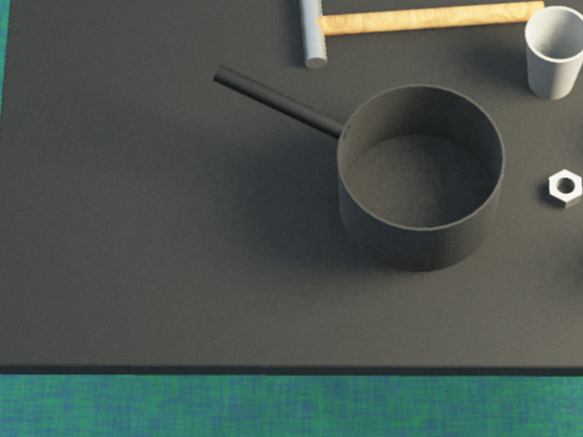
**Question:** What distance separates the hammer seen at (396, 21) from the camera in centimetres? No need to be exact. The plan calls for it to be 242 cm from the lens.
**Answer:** approx. 282 cm

